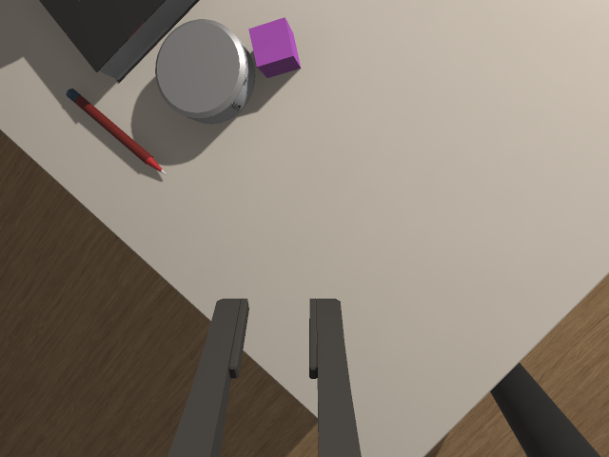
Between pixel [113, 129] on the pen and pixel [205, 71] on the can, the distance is 118 mm.
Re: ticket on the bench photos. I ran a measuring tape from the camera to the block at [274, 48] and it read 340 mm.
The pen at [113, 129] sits 396 mm from the camera.
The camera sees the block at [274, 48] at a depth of 340 mm.
